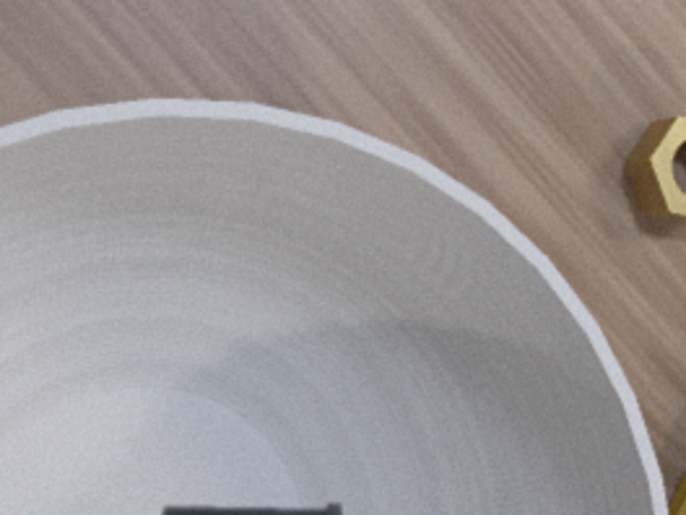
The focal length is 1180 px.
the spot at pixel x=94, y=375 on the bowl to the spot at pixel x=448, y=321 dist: 7.8 centimetres.
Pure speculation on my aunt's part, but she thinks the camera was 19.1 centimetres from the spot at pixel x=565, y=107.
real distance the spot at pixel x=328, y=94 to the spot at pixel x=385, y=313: 5.9 centimetres.
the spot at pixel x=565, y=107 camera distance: 31 centimetres.
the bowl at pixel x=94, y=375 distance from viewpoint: 26.8 centimetres.
